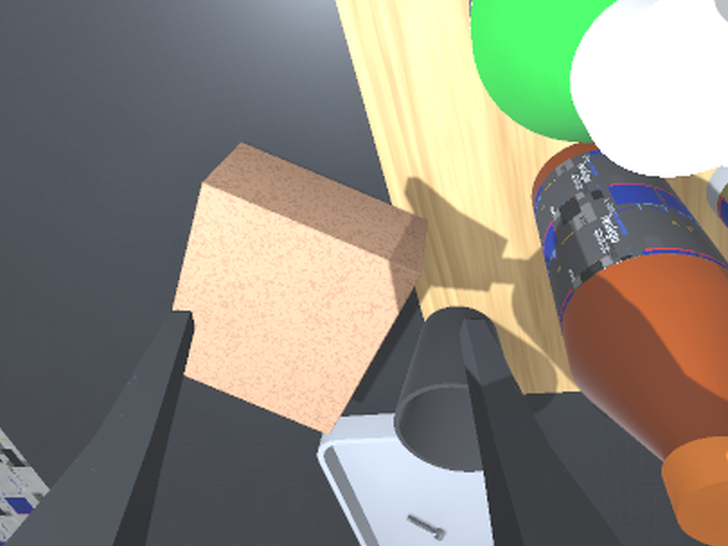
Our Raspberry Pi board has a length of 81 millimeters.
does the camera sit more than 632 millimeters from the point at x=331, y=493 No.
